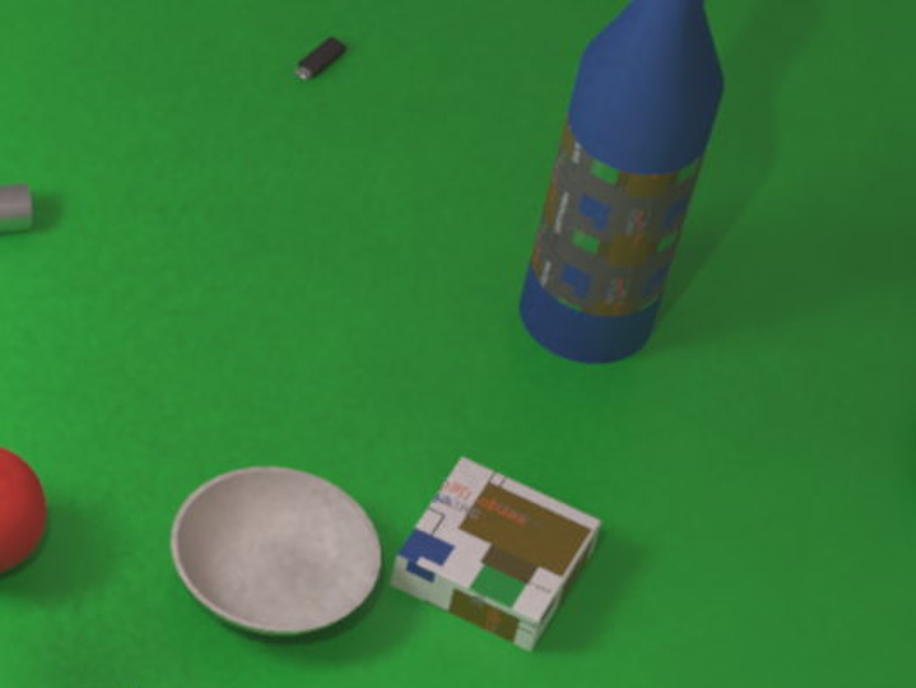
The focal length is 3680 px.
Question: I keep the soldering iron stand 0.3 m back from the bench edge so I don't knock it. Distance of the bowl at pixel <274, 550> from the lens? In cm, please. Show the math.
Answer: Physical size ≈ 10.8 cm
Edge pixels: (173, 550), (379, 550)
Size in the image = 379 − 173 = 206 px
Distance from the camera = focal length × physical size ÷ size in the image = 3680 × 10.8 ÷ 206 = 192.9 cm
